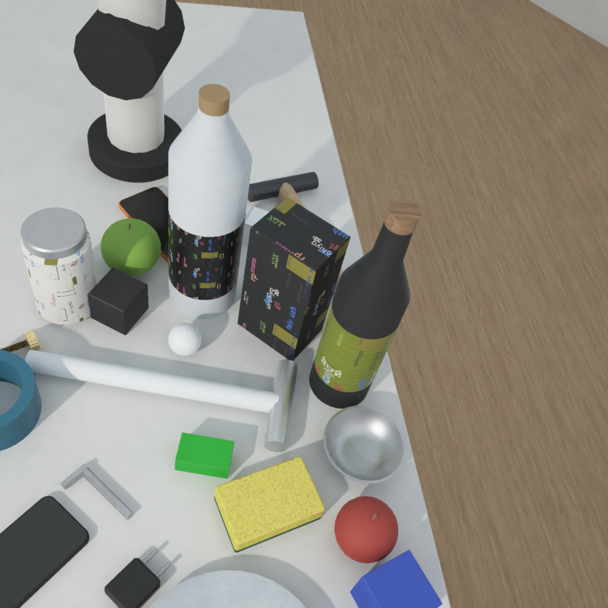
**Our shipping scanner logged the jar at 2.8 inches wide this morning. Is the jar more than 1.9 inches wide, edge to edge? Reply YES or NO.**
YES

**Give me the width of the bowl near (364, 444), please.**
3.7 inches

